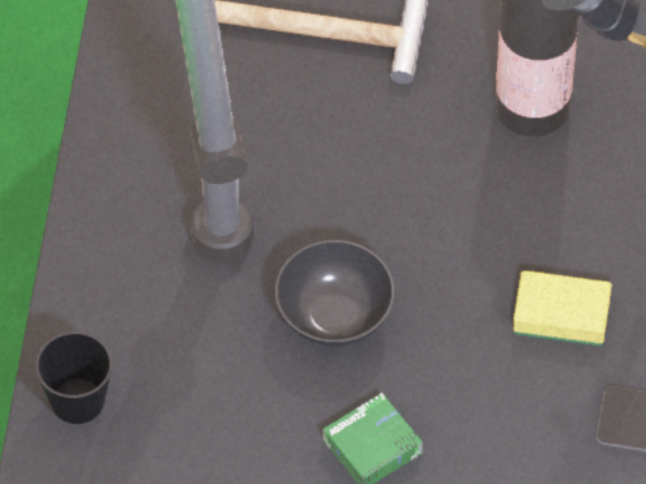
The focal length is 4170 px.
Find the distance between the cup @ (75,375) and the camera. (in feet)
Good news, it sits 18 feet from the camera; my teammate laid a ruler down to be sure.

18 feet

